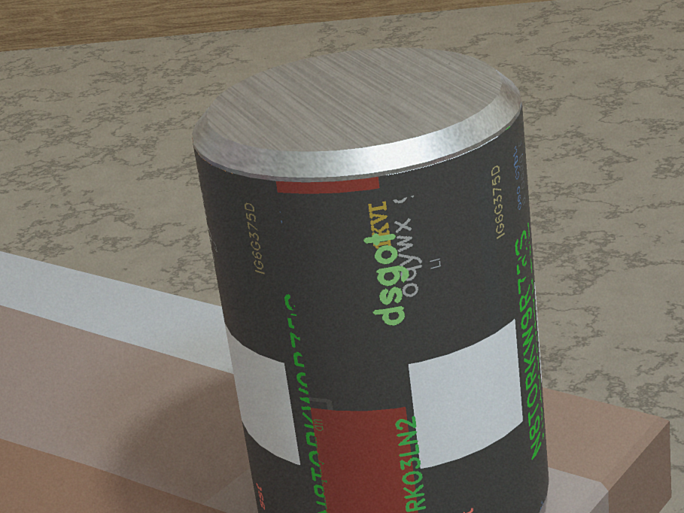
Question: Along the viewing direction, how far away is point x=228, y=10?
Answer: 367.1 cm

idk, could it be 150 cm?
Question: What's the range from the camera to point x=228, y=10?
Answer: 367.1 cm

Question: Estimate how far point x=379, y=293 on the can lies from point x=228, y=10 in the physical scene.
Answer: 344.6 cm

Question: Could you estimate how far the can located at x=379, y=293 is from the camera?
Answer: 29.8 cm

